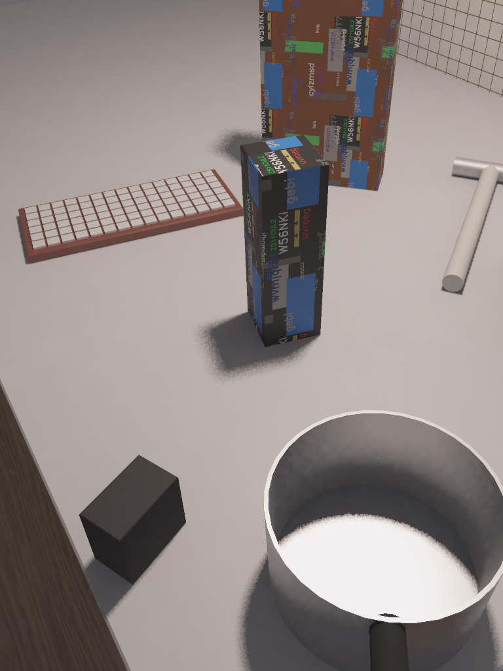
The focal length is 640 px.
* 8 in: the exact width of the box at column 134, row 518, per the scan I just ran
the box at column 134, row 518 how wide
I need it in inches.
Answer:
8 in
